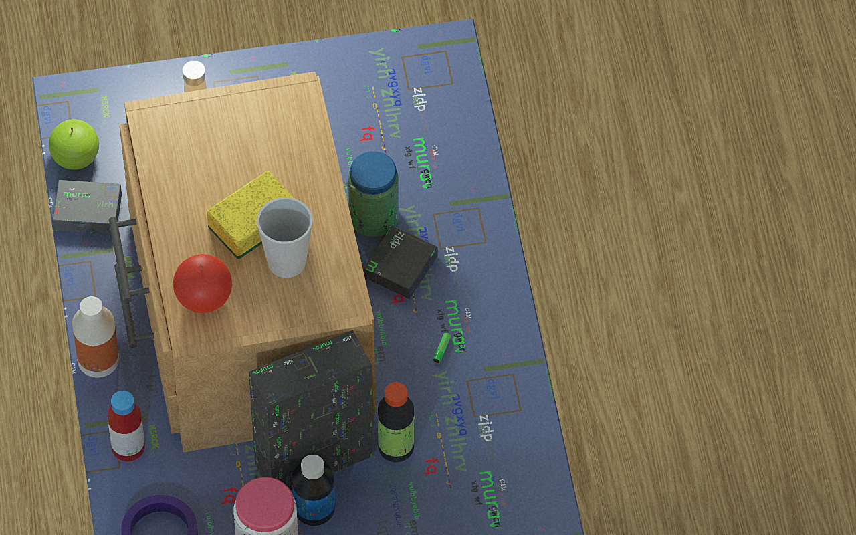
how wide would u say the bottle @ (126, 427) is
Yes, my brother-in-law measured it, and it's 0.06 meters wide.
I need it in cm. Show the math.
Real size = 6.0 cm (your figure)
There's nothing to calculate: the width is 6.0 cm.
